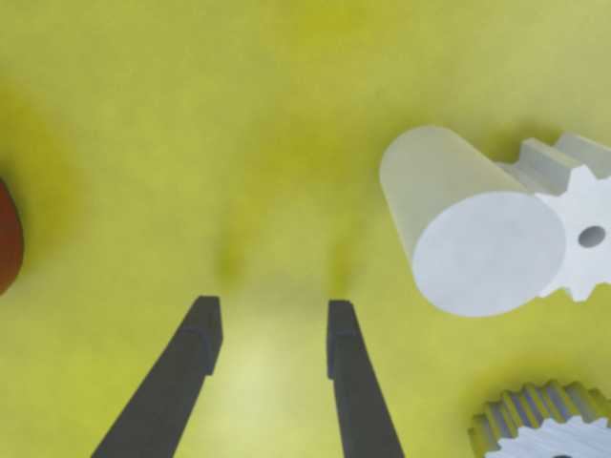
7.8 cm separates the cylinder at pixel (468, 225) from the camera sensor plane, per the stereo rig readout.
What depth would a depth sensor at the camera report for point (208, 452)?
22.1 cm
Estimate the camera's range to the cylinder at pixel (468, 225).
7.8 cm
